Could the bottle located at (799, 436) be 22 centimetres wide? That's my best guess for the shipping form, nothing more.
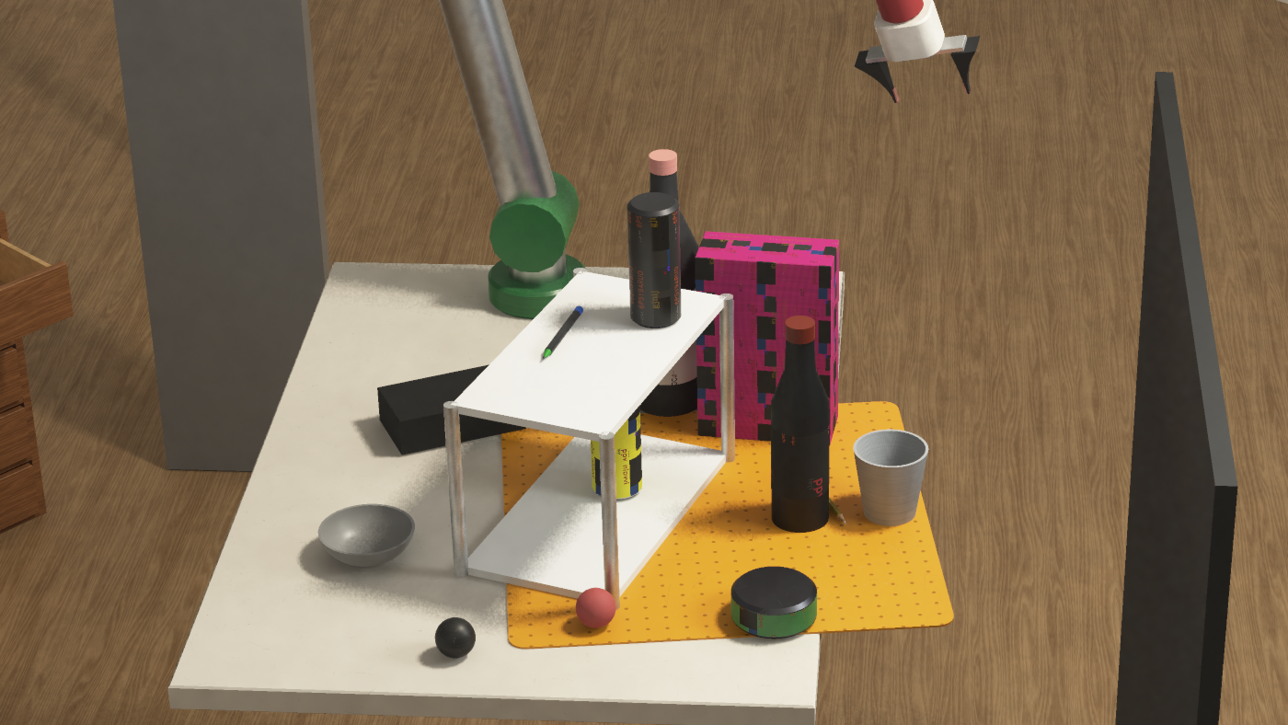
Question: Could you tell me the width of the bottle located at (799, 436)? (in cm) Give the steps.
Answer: Distance ≈ 311.0 cm
Endpoints: (771, 424), (829, 424)
Span in pixels = 829 − 771 = 58 px
Focal length ≈ 3050 px
True span = distance × span in pixels / focal length = 311.0 × 58 / 3050 = 5.9 cm
